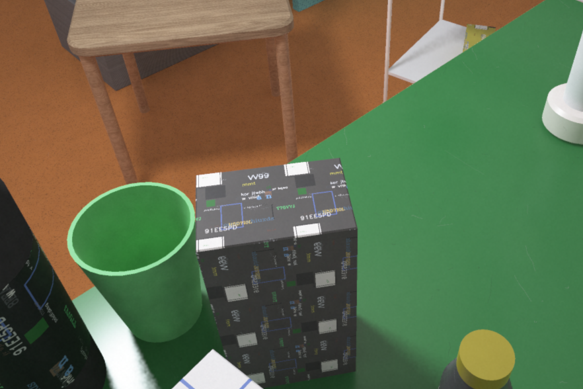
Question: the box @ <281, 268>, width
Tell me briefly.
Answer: Just about 0.089m.

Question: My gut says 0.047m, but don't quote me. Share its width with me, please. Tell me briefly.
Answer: Around 0.089m, I'd say.

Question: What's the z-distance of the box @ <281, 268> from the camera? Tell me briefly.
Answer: Maybe 0.345m.

